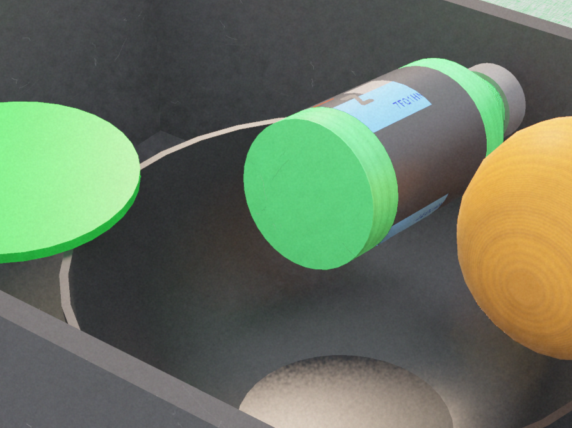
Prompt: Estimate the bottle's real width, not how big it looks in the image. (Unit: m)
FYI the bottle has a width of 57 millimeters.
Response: 0.057 metres

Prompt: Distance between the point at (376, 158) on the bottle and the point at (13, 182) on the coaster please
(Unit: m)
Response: 0.167 metres

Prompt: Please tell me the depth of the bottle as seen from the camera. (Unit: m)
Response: 0.57 metres

